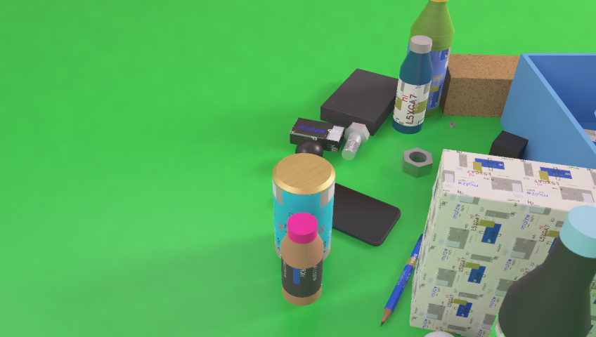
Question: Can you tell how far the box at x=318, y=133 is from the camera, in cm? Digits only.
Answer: 75.2

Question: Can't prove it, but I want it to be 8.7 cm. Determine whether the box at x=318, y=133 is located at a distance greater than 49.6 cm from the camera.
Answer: yes

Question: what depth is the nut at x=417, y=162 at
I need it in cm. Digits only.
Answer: 70.4

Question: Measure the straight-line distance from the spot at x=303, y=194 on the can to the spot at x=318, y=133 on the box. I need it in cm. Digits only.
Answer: 25.5

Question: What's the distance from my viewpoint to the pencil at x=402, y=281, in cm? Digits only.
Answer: 56.2

